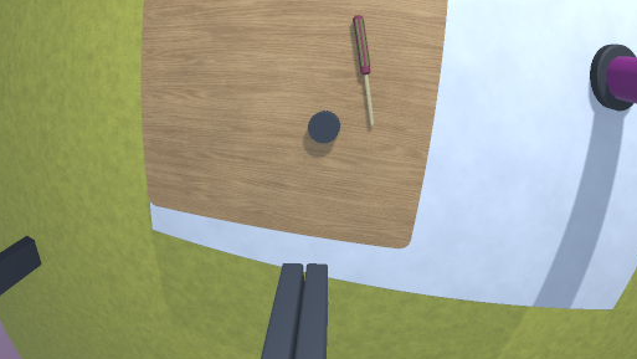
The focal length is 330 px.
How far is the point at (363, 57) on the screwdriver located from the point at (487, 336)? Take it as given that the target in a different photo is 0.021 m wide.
around 1.59 m

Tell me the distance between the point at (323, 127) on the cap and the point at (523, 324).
around 1.593 m

